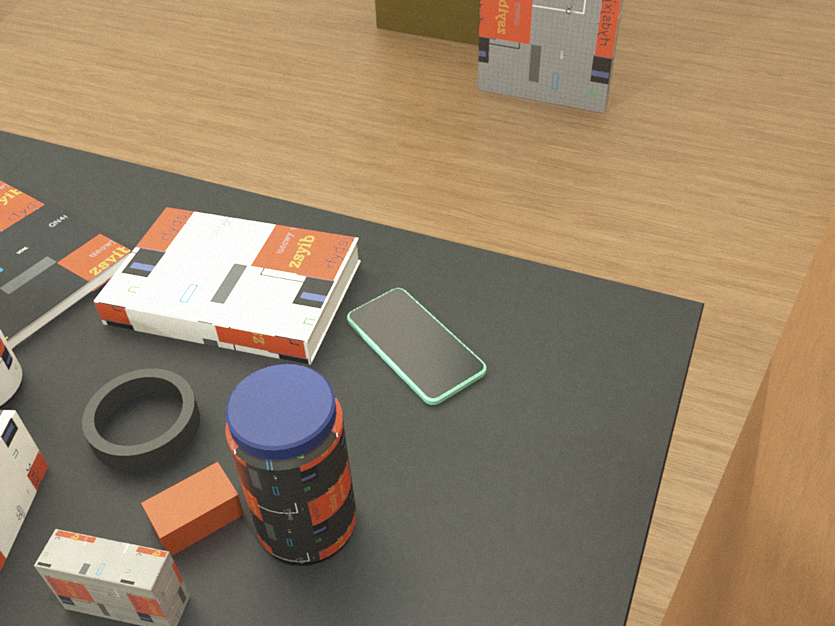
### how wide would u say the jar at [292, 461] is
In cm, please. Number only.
7.7

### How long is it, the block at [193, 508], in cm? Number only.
6.5

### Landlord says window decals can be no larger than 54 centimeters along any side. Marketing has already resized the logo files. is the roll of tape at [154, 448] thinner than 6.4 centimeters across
No.

